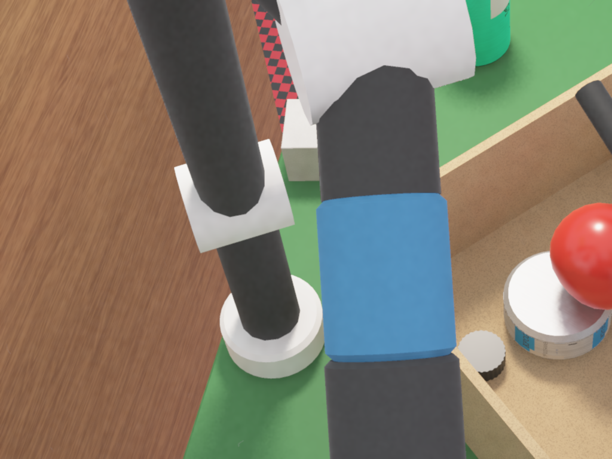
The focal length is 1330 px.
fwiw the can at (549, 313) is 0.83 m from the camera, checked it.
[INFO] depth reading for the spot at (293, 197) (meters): 0.94
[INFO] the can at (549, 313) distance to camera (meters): 0.83
